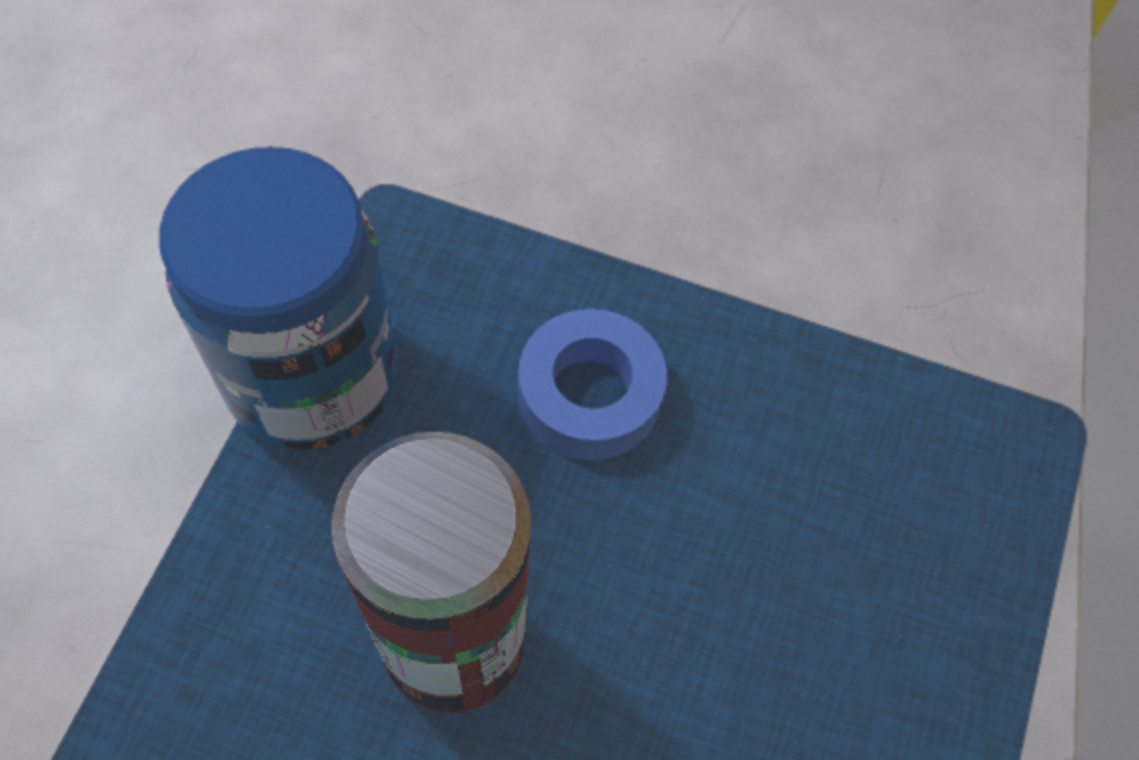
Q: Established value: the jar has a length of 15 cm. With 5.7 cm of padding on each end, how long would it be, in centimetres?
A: 26.4 cm
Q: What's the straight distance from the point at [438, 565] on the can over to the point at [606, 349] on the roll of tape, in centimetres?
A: 24.5 cm
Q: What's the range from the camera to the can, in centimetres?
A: 36 cm
